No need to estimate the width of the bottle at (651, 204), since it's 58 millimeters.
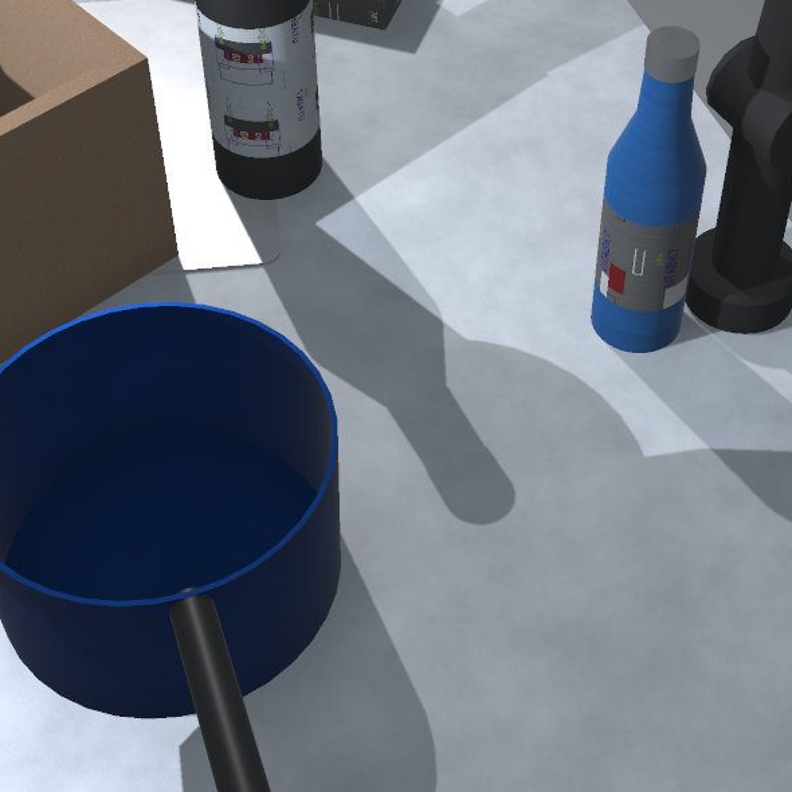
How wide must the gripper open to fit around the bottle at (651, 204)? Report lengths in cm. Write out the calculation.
True size ≈ 5.8 cm (given)
No estimate is needed, so the answer is 5.8 cm.
